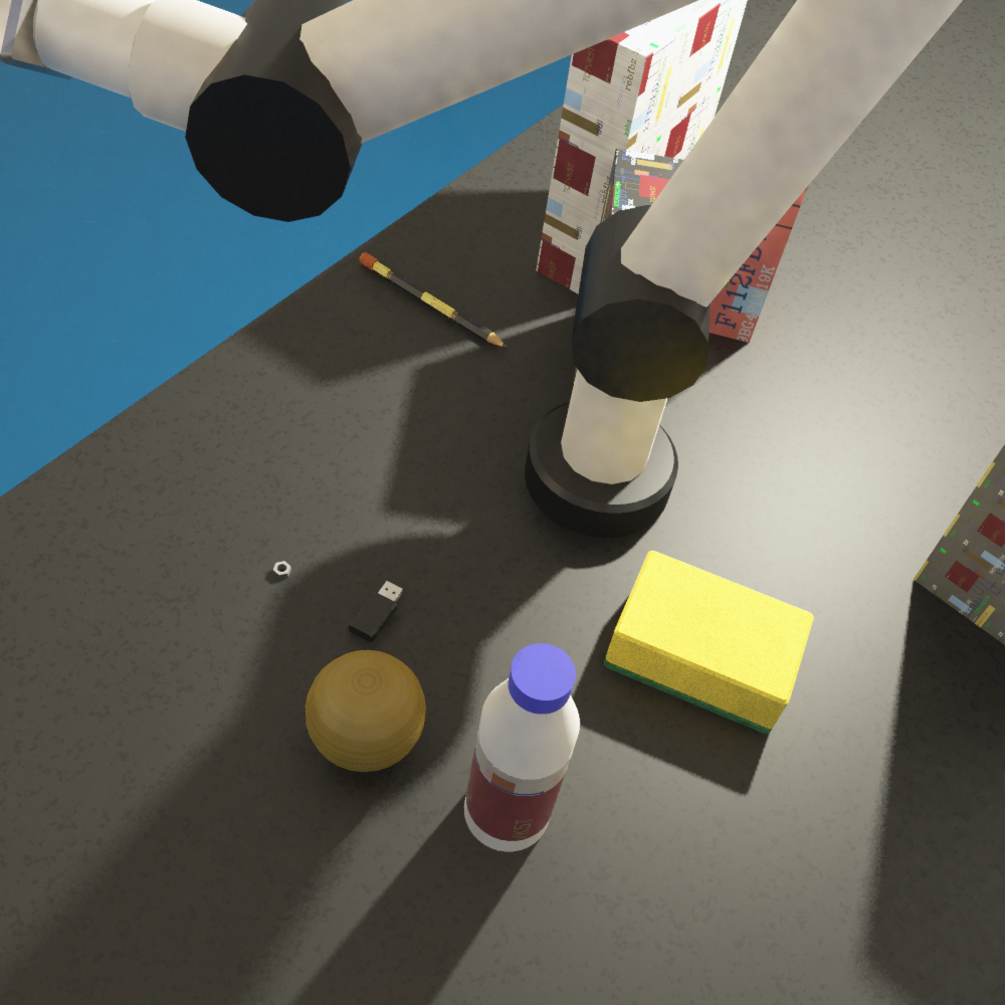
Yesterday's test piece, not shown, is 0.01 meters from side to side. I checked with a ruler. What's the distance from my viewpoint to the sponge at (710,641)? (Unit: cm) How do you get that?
True span ≈ 10.8 cm
Endpoints: (625, 605), (795, 676)
Apparent span = √((795 − 625)² + (676 − 605)²) = 184 px
Focal length ≈ 1150 px
Depth = focal length × true span ÷ apparent span = 1150 × 10.8 ÷ 184 = 67.5 cm
